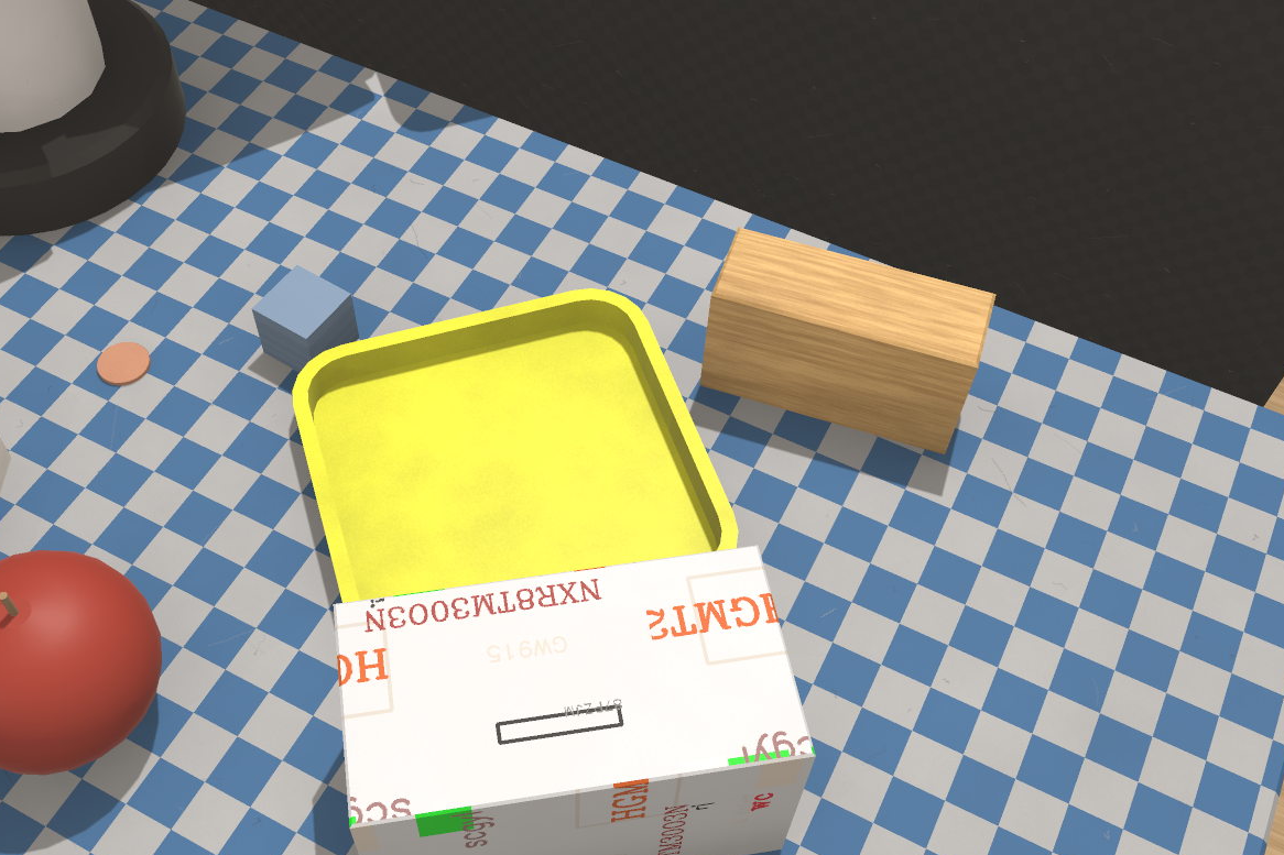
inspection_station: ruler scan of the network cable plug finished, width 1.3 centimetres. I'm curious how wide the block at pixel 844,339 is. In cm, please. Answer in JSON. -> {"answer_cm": 6.2}
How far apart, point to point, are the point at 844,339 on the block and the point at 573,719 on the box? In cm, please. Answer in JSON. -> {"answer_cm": 18.2}
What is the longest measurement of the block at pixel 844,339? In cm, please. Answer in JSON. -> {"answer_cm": 9.4}
